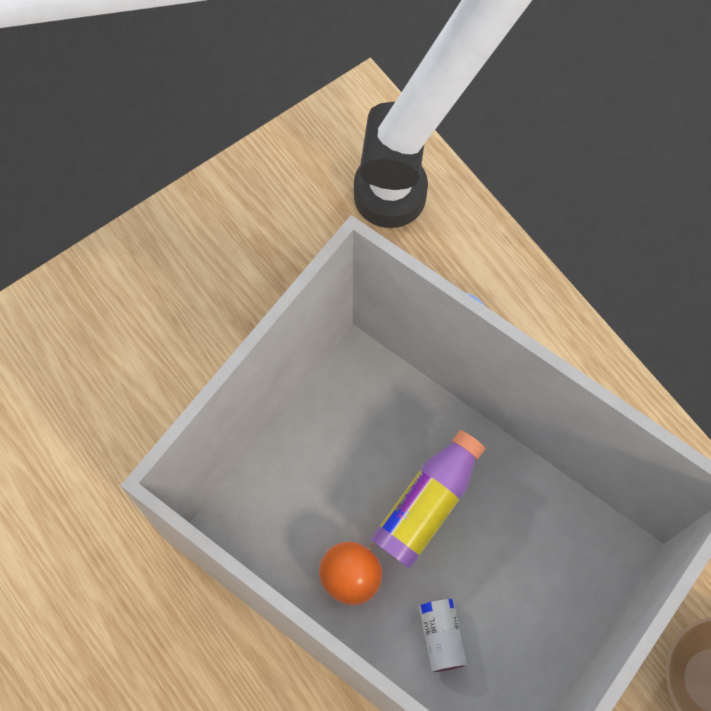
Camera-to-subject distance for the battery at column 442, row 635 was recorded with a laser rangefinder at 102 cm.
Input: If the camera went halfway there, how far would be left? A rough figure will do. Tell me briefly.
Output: That would be 51 cm.
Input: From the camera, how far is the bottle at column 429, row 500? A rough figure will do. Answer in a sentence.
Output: The depth at the bottle at column 429, row 500 is 102 cm.
